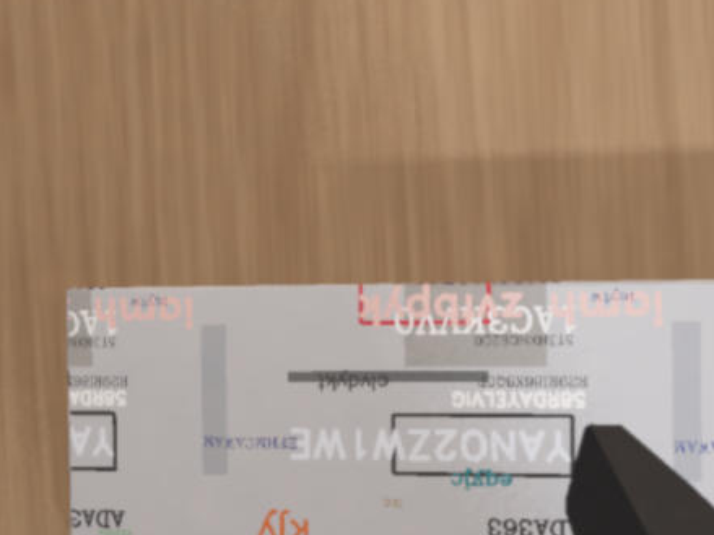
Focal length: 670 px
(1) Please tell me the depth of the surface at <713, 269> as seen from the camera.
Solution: 16.4 cm
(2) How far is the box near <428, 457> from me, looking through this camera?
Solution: 14.6 cm
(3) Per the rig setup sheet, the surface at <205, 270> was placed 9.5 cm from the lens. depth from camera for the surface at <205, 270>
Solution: 9.5 cm
